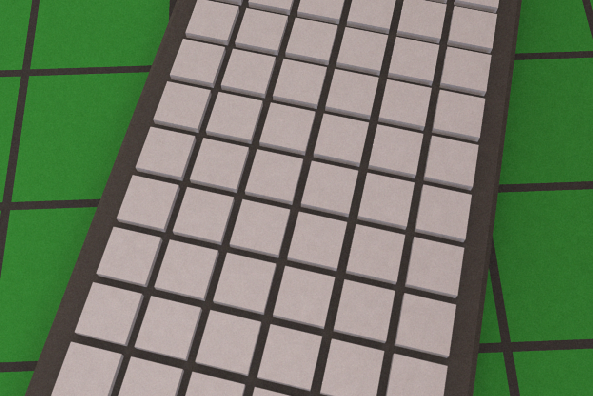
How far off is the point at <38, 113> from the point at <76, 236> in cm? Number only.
5

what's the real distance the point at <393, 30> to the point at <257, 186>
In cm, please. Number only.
8

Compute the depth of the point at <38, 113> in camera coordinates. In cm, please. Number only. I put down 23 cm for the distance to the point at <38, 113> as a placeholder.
25

